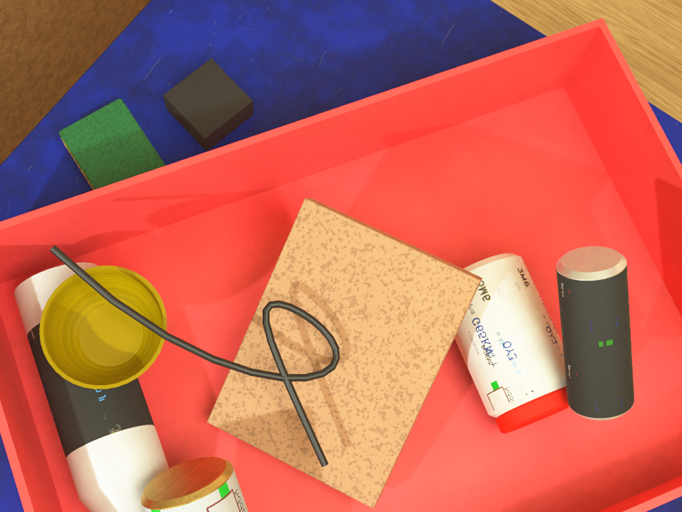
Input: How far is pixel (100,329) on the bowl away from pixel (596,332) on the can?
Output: Going straight from pixel (100,329) on the bowl to pixel (596,332) on the can covers 39.8cm.
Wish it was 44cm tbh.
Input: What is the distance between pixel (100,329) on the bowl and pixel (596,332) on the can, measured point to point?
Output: Taking depth into account, pixel (100,329) on the bowl and pixel (596,332) on the can are 39.8cm apart.
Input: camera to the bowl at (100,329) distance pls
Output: The z-distance from the camera to the bowl at (100,329) is 82.3cm.
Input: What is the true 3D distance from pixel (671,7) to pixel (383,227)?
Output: Taking depth into account, pixel (671,7) and pixel (383,227) are 107.2cm apart.
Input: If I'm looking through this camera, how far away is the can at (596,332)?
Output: The can at (596,332) has a depth from the camera of 76.4cm.
